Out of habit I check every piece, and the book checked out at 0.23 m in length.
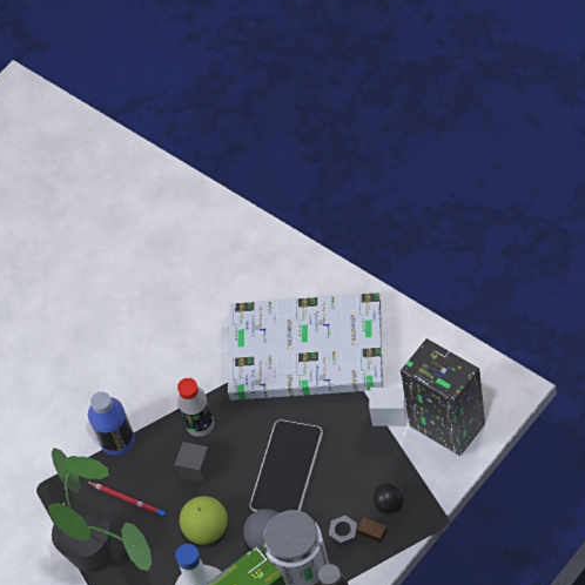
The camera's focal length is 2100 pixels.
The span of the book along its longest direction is 0.23 m.
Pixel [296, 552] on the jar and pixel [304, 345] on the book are 0.42 m apart.
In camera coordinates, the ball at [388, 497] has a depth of 2.99 m.
